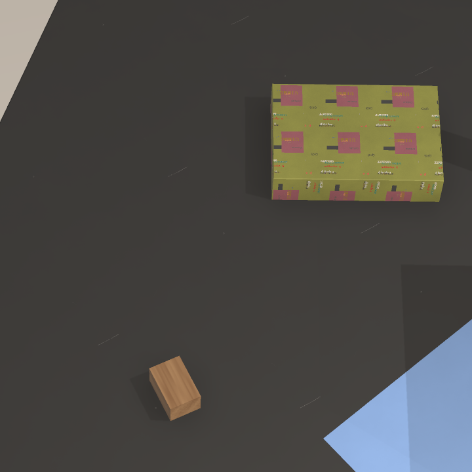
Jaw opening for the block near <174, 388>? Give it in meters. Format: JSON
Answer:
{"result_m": 0.04}
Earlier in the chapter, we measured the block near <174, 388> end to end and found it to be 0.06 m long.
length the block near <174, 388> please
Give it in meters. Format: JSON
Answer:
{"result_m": 0.06}
